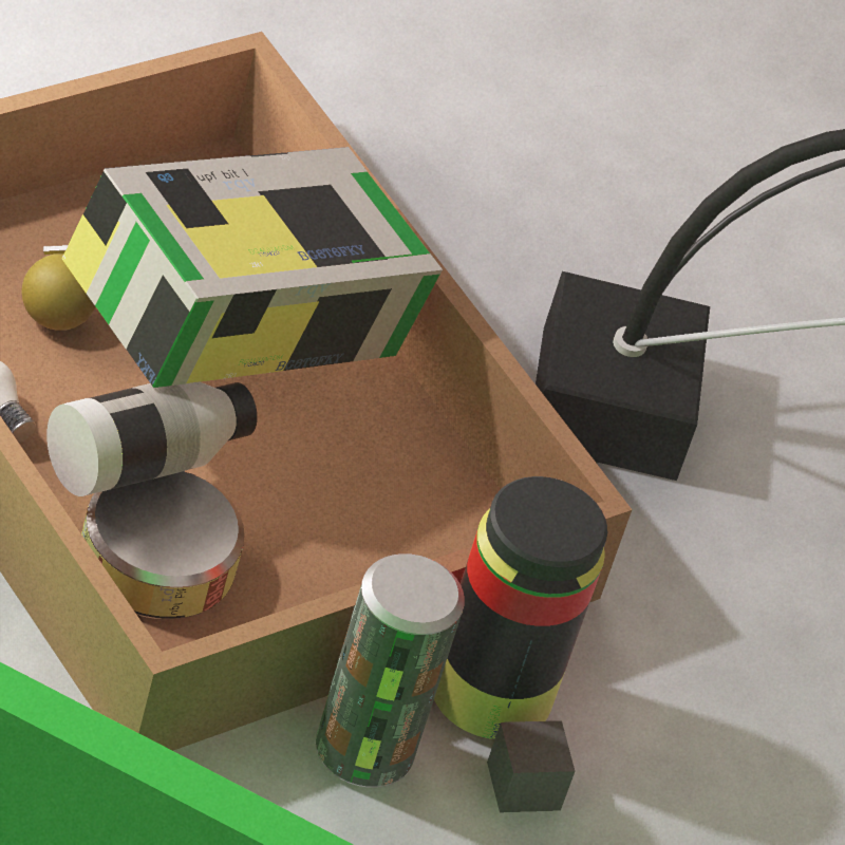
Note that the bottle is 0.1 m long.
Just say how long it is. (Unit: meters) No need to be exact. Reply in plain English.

It's 0.1 m long.

